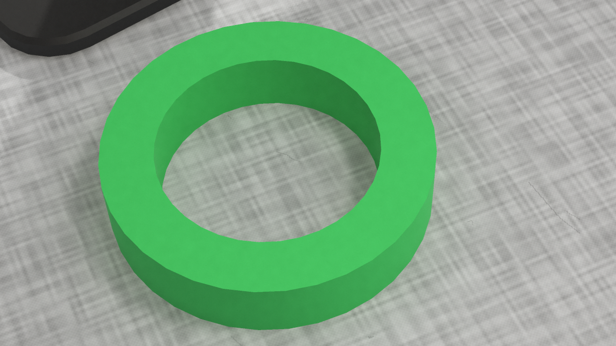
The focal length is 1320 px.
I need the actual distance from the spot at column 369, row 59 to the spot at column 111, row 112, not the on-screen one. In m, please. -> 0.091 metres
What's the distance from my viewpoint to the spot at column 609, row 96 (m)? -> 0.48 metres
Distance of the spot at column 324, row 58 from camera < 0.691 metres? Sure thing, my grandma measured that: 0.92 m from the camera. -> no
